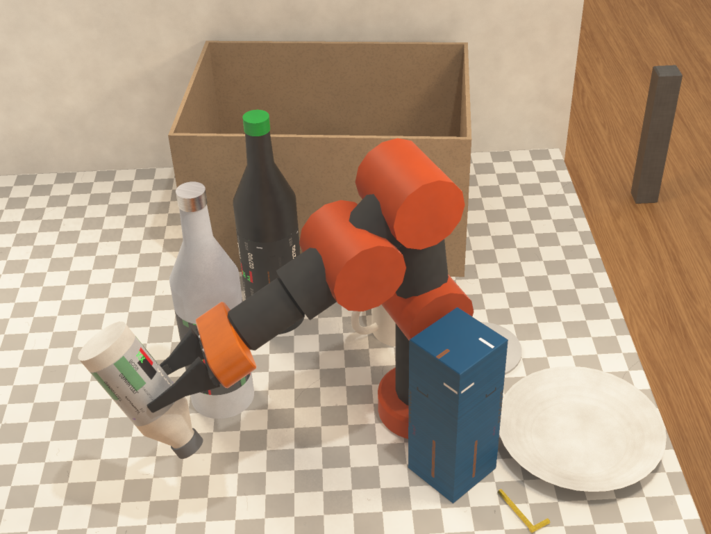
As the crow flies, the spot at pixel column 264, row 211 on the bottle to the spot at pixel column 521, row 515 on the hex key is 44.8 cm.
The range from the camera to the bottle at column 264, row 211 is 118.1 cm.
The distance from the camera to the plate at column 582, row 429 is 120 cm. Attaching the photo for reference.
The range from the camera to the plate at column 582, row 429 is 120 cm.
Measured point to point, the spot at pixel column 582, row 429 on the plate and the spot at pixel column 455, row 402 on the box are 24.7 cm apart.
